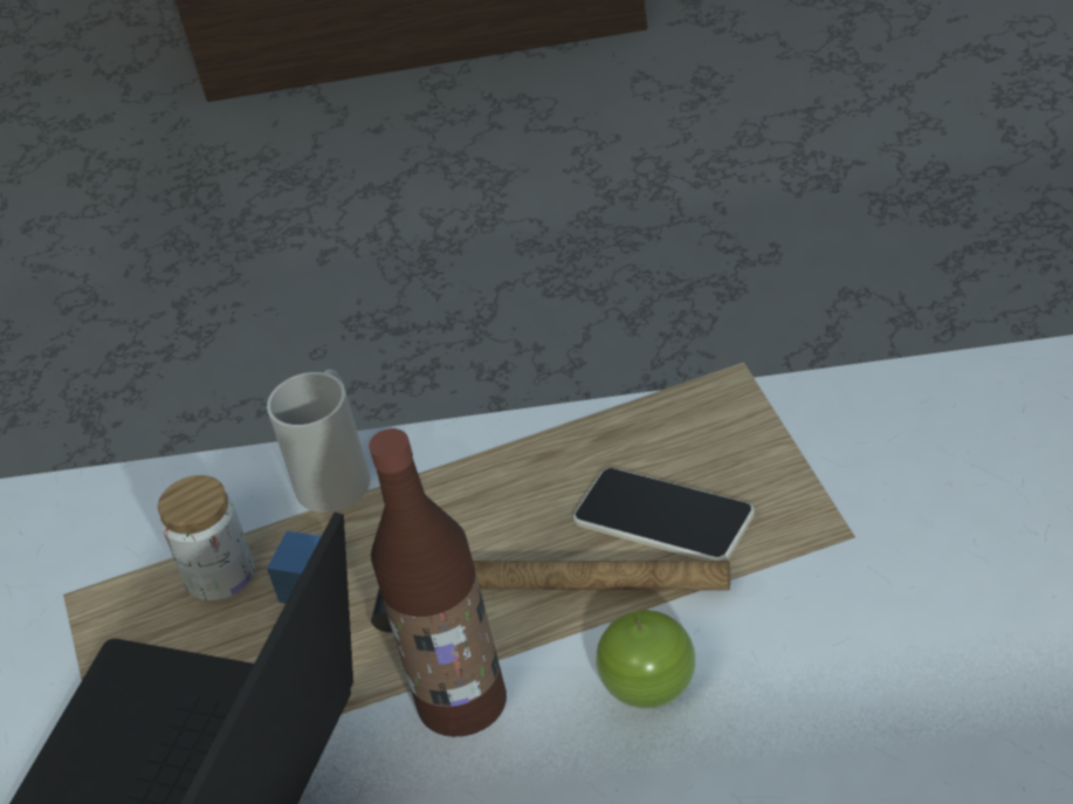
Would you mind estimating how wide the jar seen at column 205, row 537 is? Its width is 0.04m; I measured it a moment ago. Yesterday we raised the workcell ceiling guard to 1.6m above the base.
0.04m wide.

